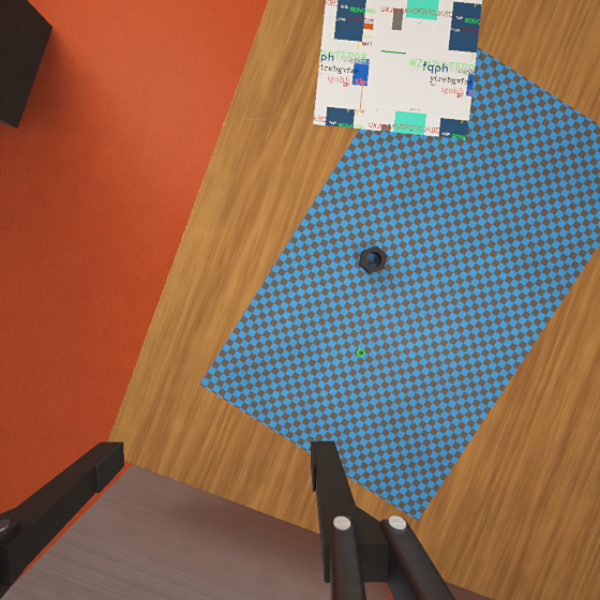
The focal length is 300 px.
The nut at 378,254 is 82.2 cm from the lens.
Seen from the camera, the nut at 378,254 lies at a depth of 82.2 cm.
